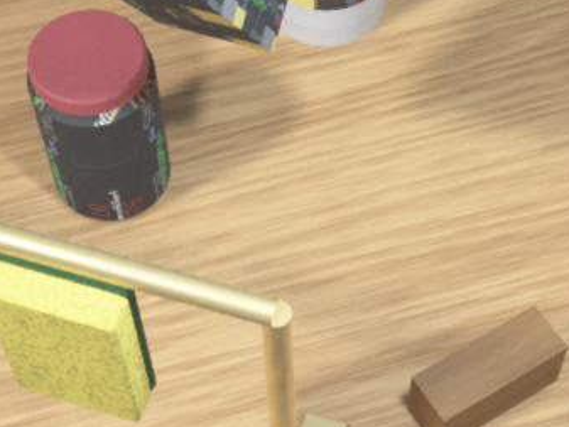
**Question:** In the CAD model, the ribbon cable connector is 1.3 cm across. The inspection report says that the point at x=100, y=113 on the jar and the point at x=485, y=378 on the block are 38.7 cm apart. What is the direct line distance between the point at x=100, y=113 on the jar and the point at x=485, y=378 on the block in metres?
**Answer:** 0.387 m.

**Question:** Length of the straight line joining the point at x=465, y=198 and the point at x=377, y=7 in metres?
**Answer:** 0.224 m.

